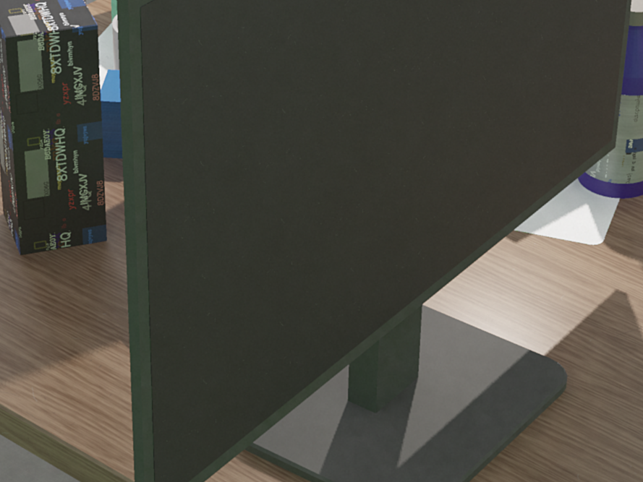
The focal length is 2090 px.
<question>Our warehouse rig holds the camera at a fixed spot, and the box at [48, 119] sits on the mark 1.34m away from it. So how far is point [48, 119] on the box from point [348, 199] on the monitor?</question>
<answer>0.31m</answer>
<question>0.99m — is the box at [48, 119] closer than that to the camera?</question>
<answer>no</answer>
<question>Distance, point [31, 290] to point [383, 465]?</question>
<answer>0.29m</answer>
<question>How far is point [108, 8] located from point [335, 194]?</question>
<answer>0.65m</answer>
